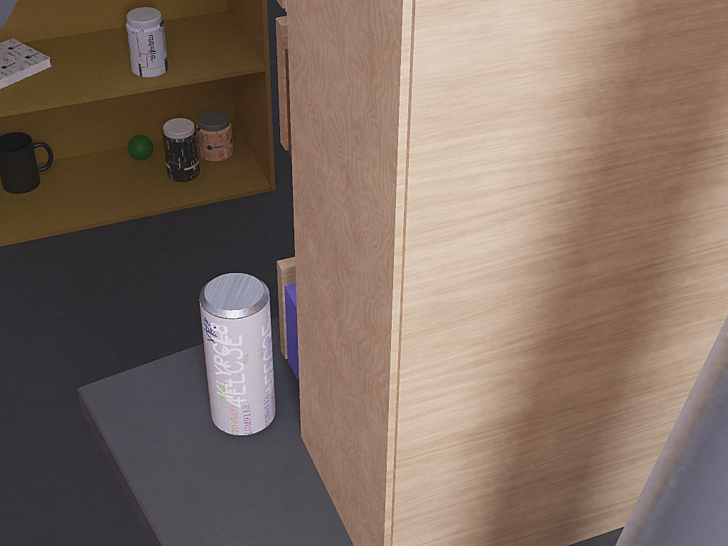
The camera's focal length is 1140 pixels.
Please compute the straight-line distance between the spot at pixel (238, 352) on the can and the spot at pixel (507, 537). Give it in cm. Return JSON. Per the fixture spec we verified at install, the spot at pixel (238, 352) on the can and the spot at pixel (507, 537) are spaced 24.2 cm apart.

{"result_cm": 24.2}

